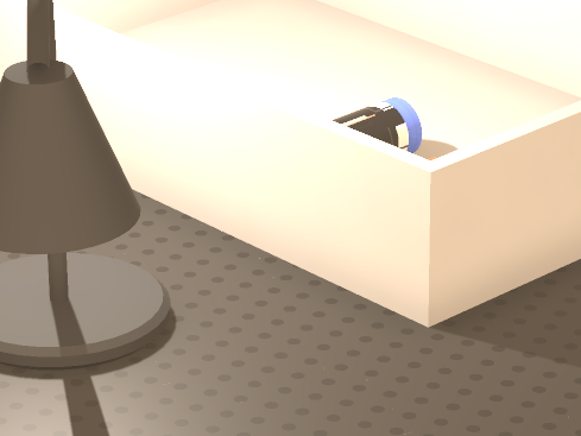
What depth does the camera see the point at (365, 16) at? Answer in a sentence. That's 2.5 m.
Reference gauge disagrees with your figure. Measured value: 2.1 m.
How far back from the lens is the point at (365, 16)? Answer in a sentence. The depth is 2.1 m.
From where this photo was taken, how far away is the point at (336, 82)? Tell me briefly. 1.99 m from the camera.
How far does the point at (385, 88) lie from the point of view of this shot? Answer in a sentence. That's 1.97 m.
